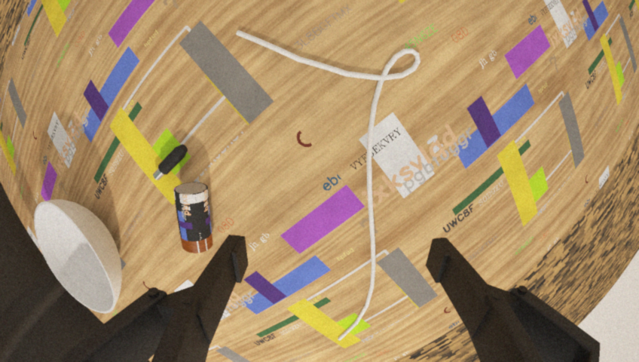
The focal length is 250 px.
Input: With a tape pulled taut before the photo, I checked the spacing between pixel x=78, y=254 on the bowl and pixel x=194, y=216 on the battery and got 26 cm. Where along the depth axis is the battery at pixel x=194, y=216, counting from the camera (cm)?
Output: That's 20 cm.
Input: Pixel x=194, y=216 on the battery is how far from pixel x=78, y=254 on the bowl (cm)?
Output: It comes to 26 cm.
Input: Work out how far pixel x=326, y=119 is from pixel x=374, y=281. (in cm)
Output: 18 cm
